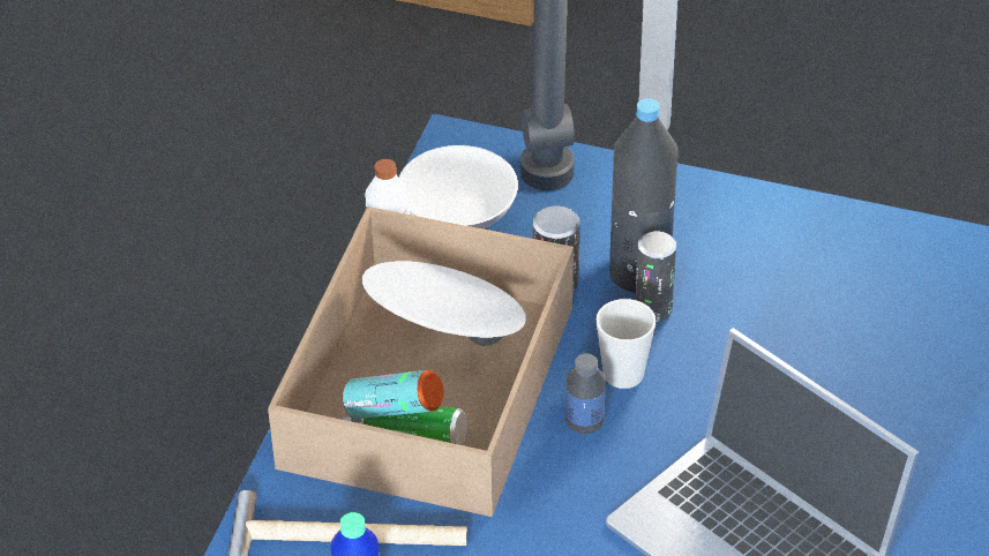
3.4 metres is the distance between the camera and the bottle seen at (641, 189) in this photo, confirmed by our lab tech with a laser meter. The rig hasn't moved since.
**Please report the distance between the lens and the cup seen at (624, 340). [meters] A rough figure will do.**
3.3 metres

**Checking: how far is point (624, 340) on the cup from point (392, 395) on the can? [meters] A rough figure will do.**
0.4 metres

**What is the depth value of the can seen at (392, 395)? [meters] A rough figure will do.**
3.2 metres

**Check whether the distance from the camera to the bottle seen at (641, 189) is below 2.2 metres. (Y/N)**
N

